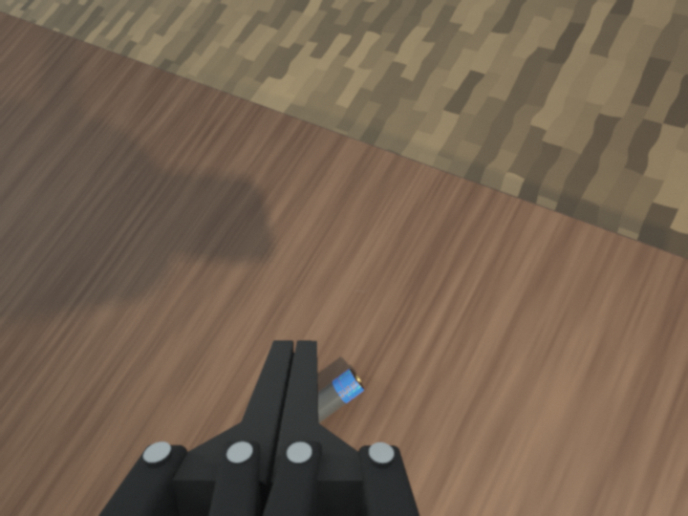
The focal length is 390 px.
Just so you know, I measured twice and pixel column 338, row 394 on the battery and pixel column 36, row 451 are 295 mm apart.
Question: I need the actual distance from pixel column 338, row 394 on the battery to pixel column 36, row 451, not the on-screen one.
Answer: 295 mm

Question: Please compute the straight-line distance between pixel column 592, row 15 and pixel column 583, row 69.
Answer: 244 mm

